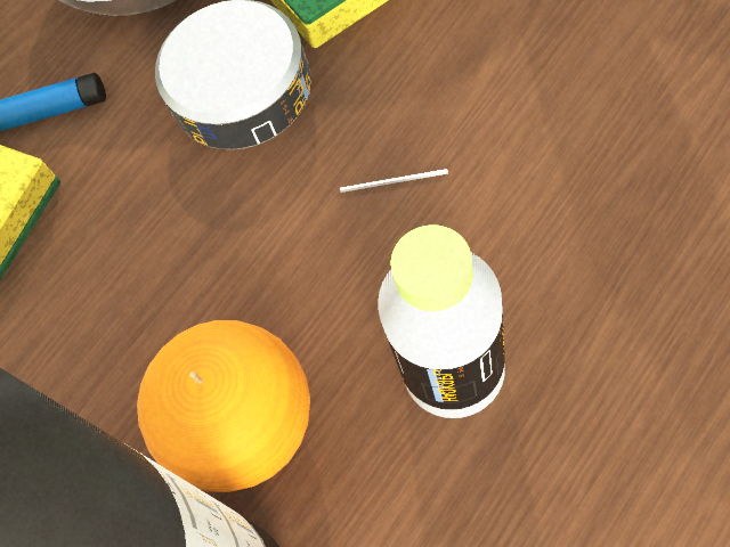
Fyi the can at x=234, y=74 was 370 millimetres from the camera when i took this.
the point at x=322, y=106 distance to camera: 388 millimetres
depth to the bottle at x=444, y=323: 257 millimetres
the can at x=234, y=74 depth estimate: 370 millimetres
